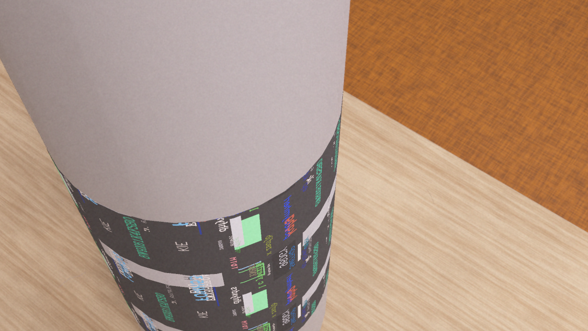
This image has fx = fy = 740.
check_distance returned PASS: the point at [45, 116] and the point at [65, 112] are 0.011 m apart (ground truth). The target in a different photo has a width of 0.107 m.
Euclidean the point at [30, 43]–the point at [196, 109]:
0.034 m
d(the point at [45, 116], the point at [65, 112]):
0.011 m
